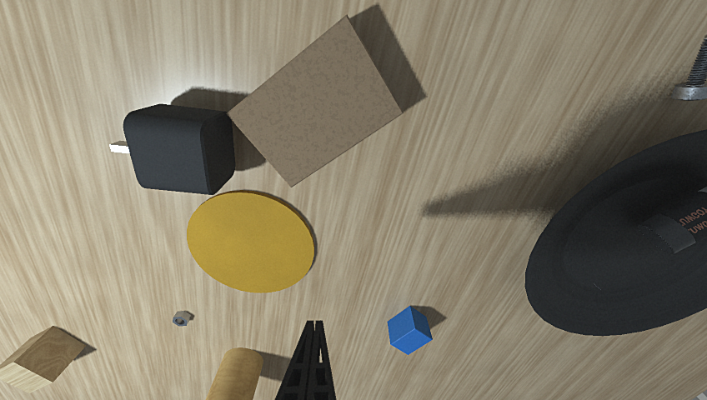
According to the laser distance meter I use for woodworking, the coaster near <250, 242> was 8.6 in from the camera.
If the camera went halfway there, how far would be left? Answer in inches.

4.3 in

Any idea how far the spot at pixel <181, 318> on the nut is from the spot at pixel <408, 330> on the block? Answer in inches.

about 8.3 in

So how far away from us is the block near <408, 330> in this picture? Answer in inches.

about 9.5 in

